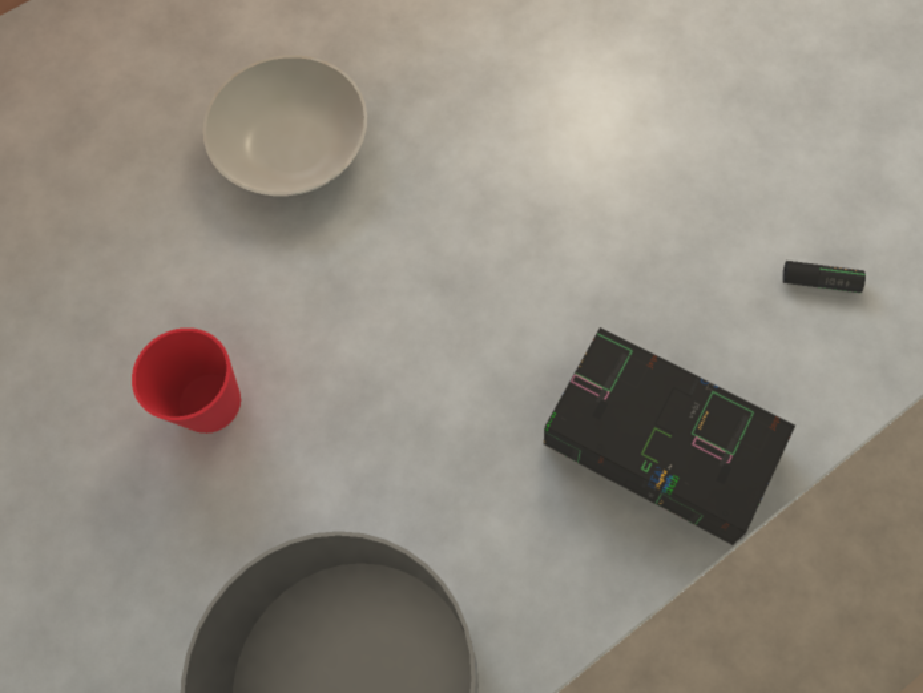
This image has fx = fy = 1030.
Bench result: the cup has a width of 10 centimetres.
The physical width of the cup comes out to 10 centimetres.
